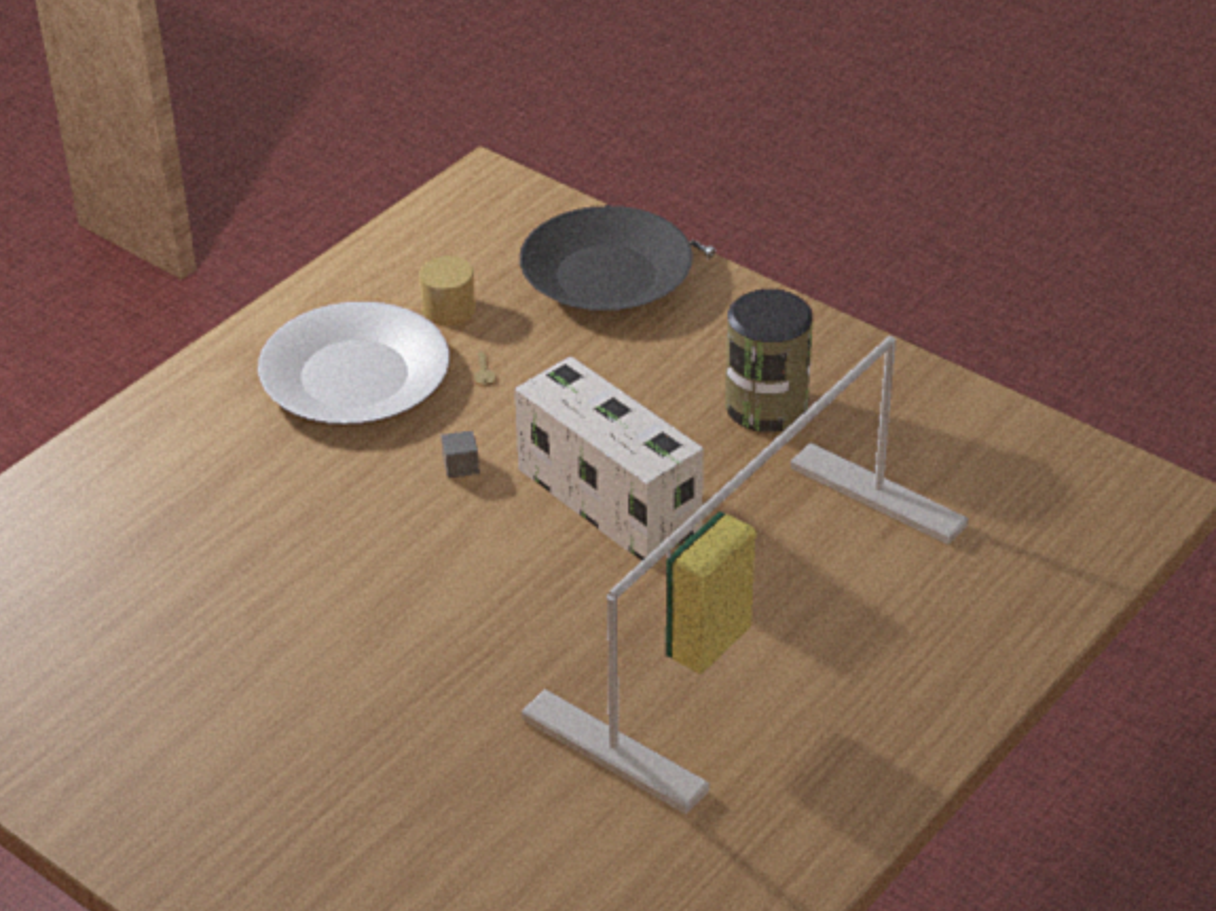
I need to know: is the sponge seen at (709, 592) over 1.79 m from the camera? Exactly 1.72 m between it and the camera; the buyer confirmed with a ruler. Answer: no
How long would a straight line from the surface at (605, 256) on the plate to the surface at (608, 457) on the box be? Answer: about 0.38 m
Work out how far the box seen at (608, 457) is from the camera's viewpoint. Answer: about 1.9 m
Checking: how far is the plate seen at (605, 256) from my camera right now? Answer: about 2.23 m
